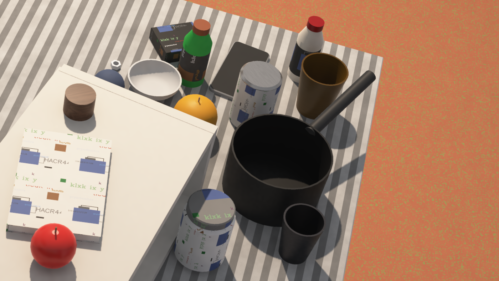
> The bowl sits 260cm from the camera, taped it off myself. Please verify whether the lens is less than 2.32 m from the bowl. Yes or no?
no
